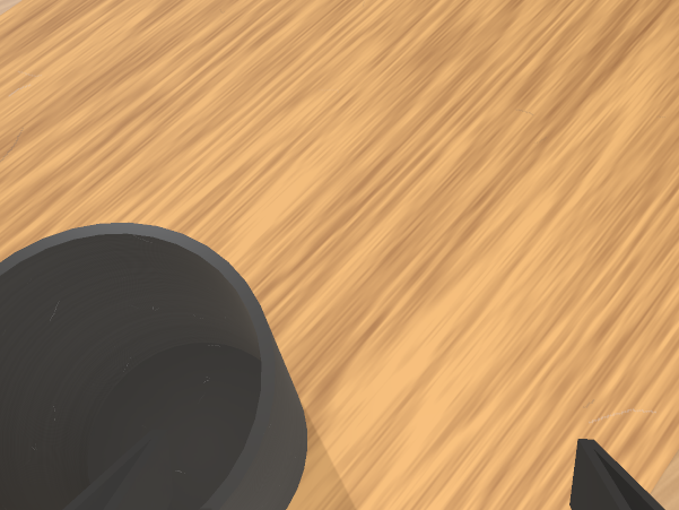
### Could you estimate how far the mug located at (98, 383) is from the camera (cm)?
22.5 centimeters

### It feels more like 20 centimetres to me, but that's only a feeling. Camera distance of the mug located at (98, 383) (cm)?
22.5 centimeters

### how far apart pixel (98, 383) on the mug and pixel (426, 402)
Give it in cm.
11.4 centimeters

